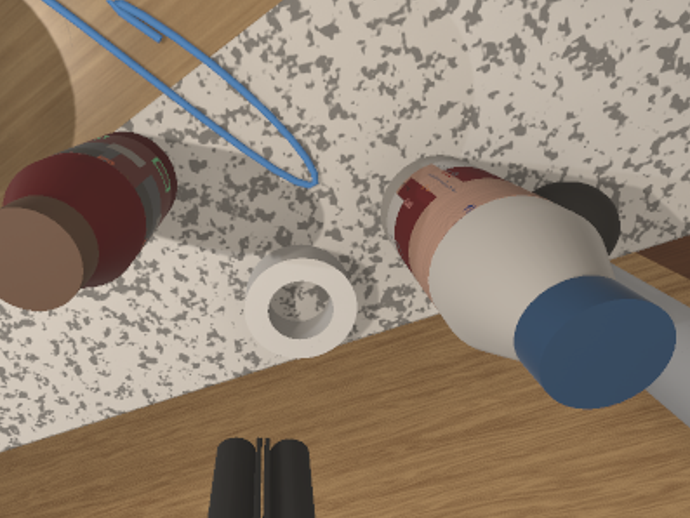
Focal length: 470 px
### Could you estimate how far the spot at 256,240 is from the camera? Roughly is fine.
23 centimeters.

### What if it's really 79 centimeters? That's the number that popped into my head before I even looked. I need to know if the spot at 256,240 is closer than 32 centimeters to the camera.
Yep.

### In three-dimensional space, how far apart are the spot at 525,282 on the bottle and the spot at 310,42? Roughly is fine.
14 centimeters.

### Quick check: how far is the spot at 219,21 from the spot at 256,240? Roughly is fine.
9 centimeters.

